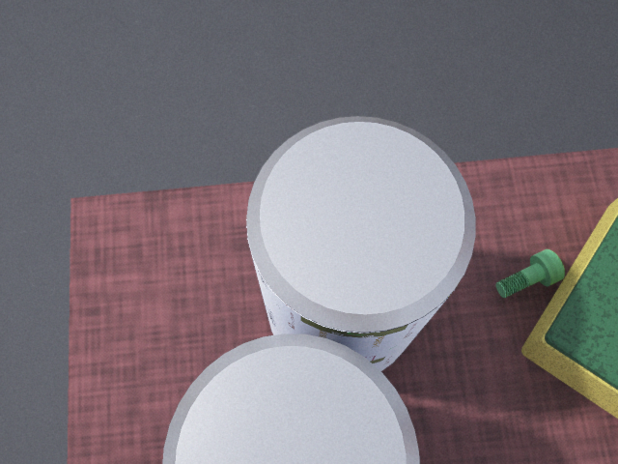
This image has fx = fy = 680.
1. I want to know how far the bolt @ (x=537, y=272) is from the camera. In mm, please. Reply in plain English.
Around 301 millimetres.
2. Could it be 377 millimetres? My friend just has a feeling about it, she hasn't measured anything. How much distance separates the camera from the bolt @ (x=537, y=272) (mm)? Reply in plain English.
The bolt @ (x=537, y=272) sits about 301 millimetres away.
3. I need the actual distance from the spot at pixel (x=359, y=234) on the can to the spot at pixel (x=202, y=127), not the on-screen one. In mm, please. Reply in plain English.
Estimated: 1037 millimetres.
